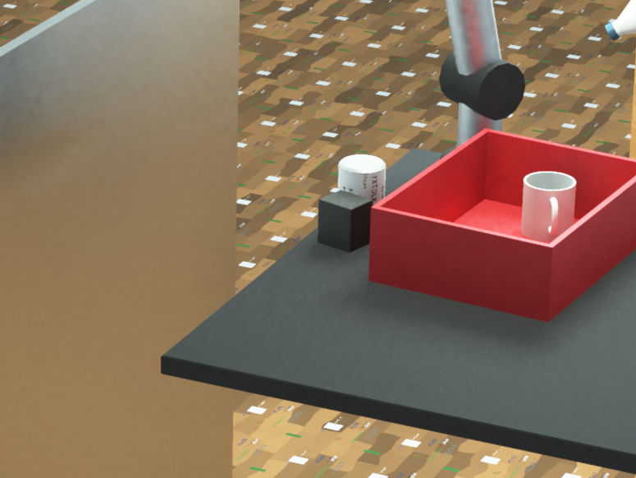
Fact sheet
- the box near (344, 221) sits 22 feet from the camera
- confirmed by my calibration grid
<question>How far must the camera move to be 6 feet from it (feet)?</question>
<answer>16 feet</answer>
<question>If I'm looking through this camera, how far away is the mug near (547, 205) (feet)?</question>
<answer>22.2 feet</answer>
